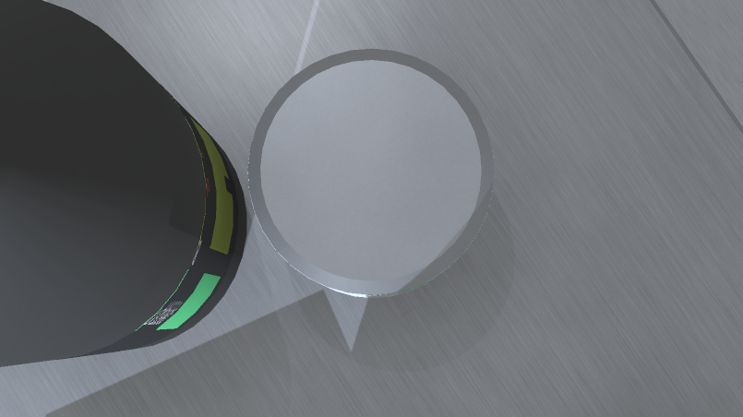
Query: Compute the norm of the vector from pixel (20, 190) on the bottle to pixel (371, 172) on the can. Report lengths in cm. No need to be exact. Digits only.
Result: 19
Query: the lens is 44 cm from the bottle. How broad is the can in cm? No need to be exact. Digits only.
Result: 8
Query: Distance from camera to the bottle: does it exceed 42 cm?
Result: yes
